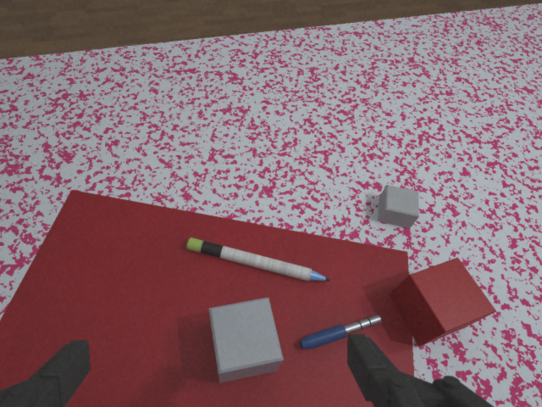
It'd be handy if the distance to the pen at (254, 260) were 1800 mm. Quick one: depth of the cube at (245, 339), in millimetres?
That's 230 mm.
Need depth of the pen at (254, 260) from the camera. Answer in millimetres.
Somewhere near 292 mm.
